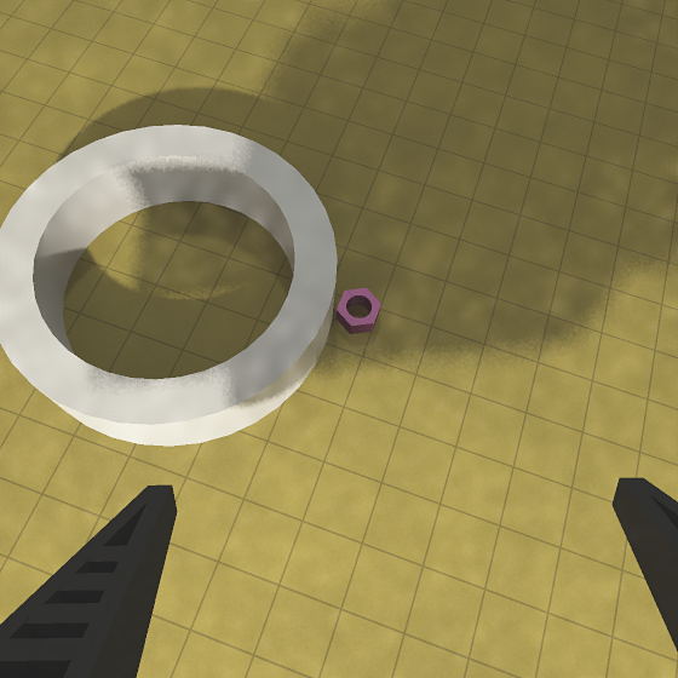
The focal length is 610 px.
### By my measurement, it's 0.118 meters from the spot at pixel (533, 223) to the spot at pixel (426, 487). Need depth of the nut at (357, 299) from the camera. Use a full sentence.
The distance between the lens and the nut at (357, 299) is 0.226 meters.

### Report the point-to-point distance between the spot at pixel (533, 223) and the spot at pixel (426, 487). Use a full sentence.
A straight line from the spot at pixel (533, 223) to the spot at pixel (426, 487) would be 0.118 meters long.

